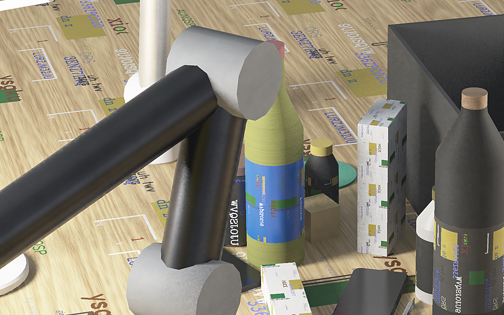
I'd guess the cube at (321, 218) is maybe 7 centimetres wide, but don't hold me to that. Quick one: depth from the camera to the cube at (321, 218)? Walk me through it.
Real span ≈ 5.0 cm
Edge pixels: (304, 218), (340, 218)
Apparent span = 340 - 304 = 36 px
Focal length ≈ 1990 px
Distance = focal length · real span / apparent span = 1990 · 5.0 / 36 = 276.4 cm
